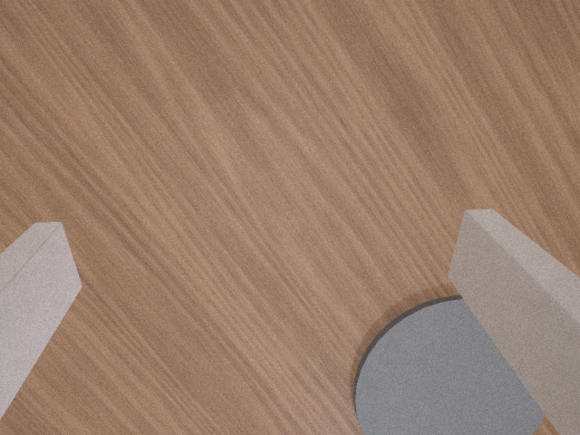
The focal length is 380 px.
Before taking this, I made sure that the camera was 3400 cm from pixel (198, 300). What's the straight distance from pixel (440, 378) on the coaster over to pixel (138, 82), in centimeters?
18.5 cm.
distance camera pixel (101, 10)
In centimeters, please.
13.8 cm.
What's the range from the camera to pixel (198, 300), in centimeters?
About 16.7 cm, going by the photo. Is 3400 cm a typo?
